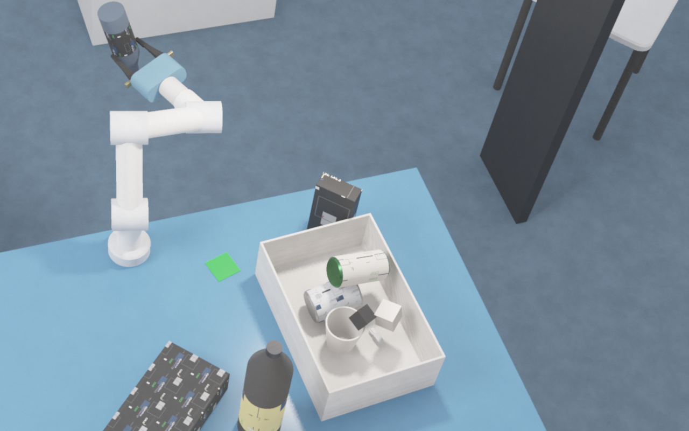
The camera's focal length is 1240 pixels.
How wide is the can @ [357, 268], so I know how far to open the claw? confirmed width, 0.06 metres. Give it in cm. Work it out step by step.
Real size ≈ 6.0 cm (given)
So the width is 6.0 cm.
